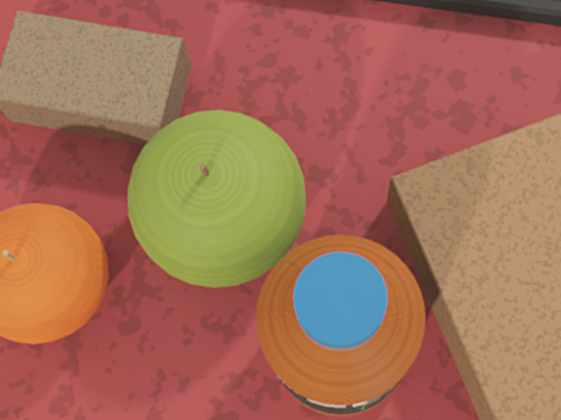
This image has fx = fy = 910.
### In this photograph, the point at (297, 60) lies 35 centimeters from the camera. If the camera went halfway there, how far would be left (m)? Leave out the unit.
0.175

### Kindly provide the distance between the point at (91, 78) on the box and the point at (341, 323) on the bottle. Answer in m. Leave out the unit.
0.153

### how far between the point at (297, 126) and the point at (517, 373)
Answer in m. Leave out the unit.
0.123

